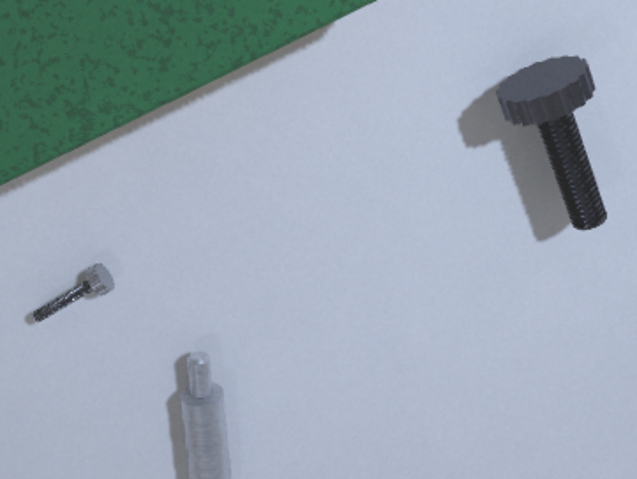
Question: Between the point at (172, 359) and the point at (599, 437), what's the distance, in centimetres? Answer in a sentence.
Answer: It's about 11.1 cm.

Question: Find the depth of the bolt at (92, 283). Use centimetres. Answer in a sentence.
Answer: The camera is 22.7 cm from the bolt at (92, 283).

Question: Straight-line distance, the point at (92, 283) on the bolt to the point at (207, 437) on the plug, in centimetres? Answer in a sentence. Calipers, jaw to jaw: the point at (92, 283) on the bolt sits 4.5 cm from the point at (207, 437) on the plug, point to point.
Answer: I'll go with the given 4.5 cm.

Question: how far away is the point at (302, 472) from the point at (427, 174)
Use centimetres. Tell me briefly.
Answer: 8.3 cm

